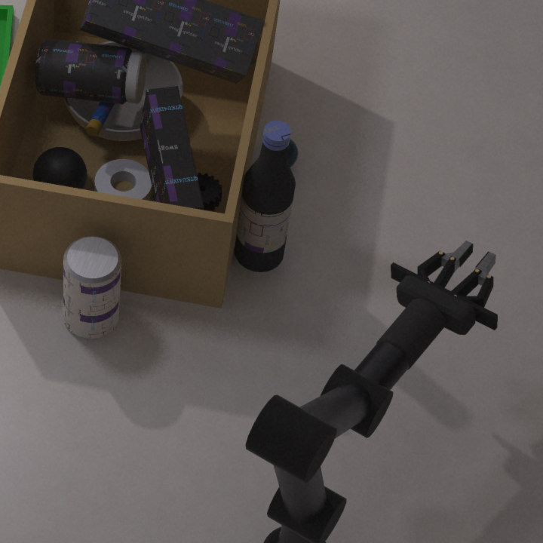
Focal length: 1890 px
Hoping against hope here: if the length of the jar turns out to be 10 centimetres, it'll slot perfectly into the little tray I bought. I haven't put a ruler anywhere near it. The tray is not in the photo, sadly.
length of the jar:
13 centimetres.
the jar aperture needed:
7 centimetres.
